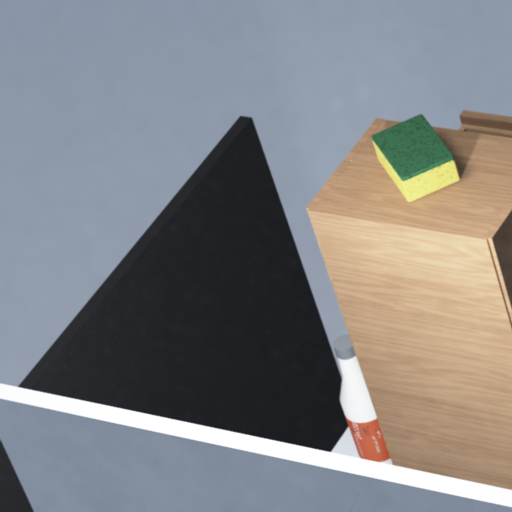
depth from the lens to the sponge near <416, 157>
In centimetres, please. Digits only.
316
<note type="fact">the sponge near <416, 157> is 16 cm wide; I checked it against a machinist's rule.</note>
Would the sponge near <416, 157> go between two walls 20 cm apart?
Yes
